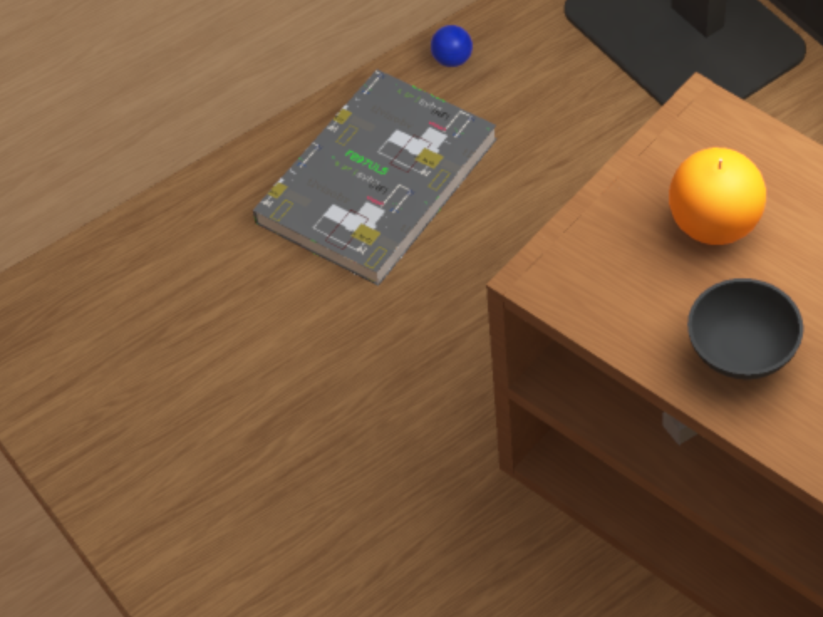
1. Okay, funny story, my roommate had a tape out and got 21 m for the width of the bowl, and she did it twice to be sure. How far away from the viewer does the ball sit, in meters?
roughly 1.97 m
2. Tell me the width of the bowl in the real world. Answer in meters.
That 21 m doesn't fit this picture. I'd estimate 0.09 m.
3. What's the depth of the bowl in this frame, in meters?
roughly 1.48 m
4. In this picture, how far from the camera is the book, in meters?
roughly 1.89 m
